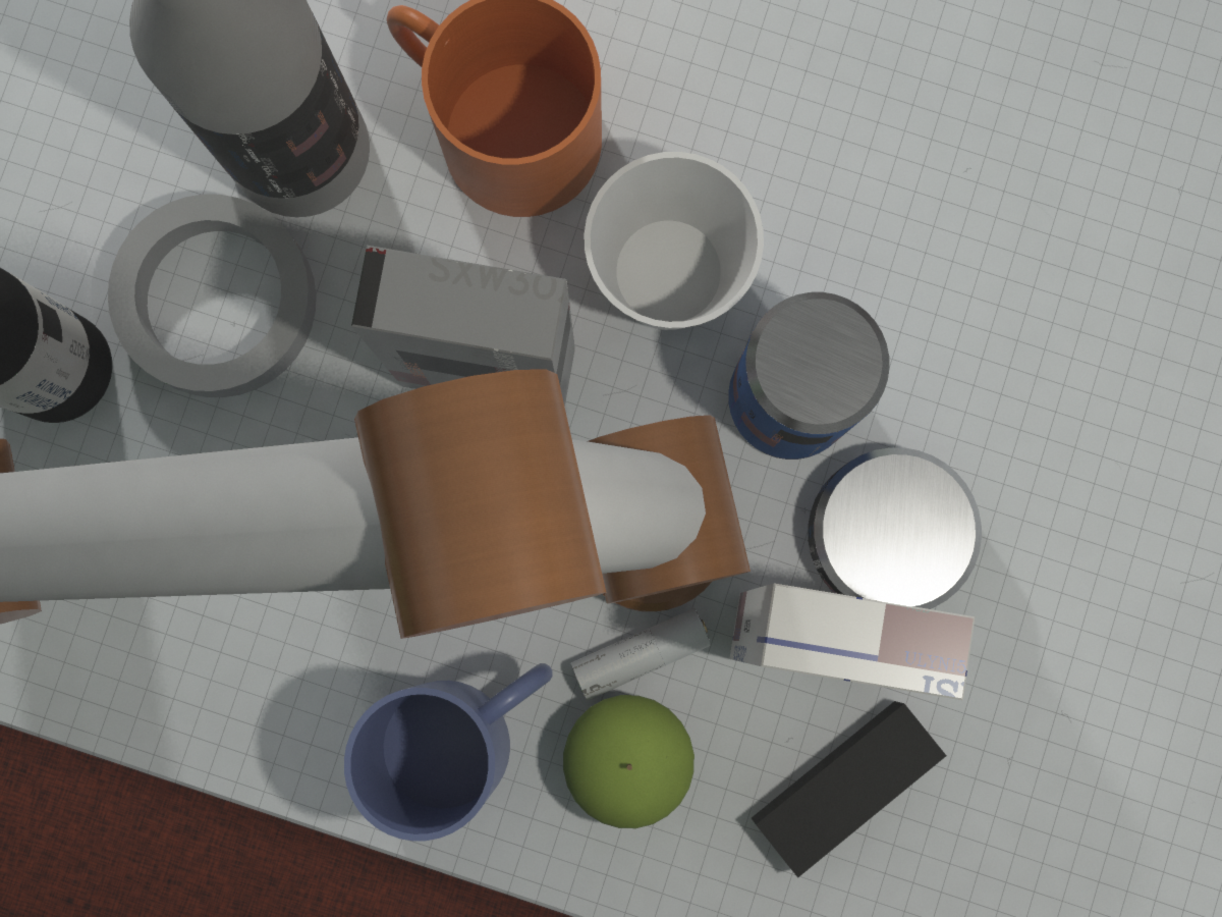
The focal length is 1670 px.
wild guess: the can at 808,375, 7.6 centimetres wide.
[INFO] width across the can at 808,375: 6.4 centimetres
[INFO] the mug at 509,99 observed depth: 89.5 centimetres
